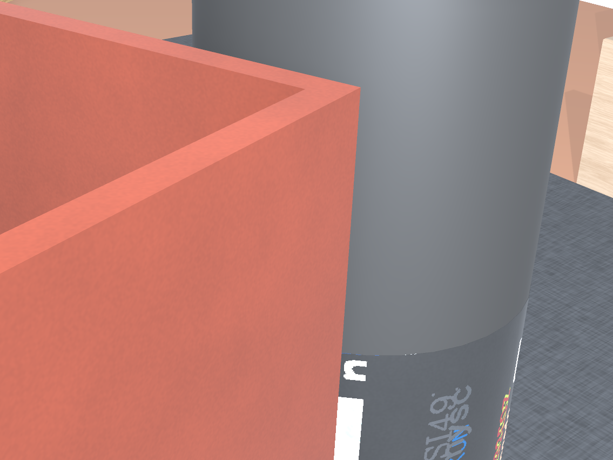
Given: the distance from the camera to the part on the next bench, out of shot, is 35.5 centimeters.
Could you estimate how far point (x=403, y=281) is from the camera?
20.8 centimeters

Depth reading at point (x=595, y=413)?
45.7 centimeters

